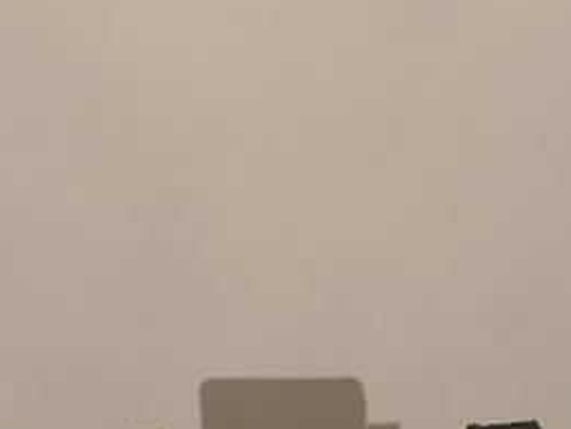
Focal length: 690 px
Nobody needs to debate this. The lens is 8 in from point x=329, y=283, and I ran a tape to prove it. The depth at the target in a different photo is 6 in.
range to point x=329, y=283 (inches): 8
